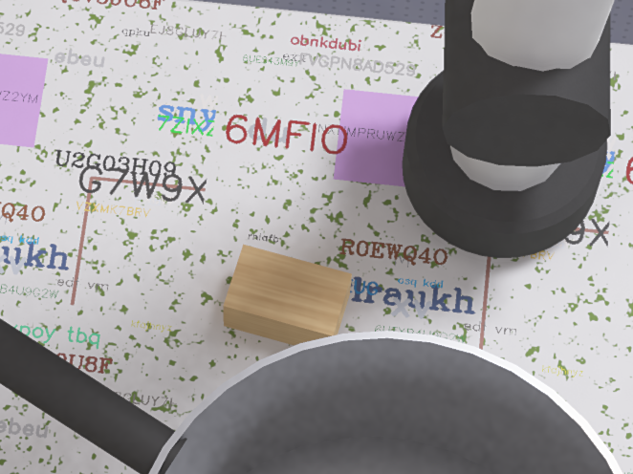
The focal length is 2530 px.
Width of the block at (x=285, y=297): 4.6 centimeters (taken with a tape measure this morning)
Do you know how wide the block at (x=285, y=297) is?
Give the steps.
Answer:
True size = 4.6 cm (given)
No estimate is needed, so the answer is 4.6 cm.
